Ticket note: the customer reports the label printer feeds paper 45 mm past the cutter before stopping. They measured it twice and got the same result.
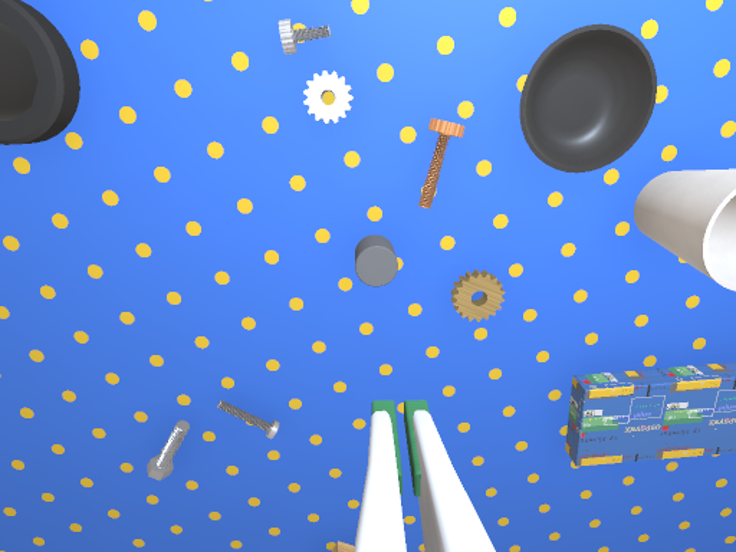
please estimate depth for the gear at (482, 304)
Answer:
Estimated at 339 mm.
